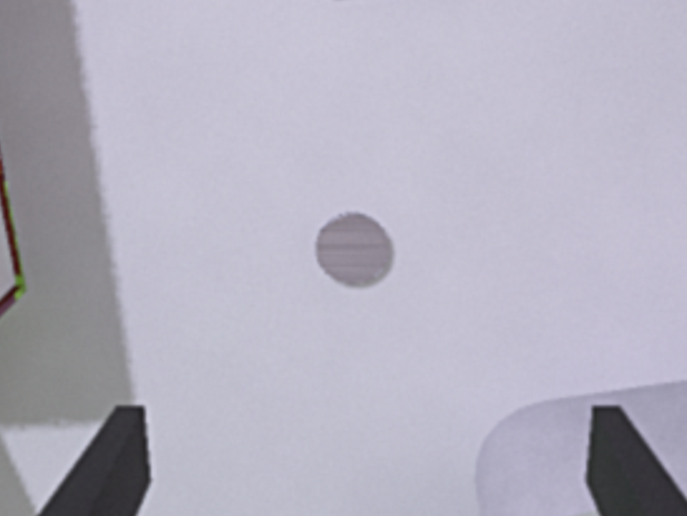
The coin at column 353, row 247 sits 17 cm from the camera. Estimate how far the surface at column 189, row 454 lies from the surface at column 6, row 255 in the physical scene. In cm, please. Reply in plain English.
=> I get 6.3 cm.
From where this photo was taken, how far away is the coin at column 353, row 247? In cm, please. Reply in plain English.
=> 17 cm, going by the figure you gave.
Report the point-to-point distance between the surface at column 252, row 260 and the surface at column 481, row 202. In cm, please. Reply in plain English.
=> I get 5.2 cm.
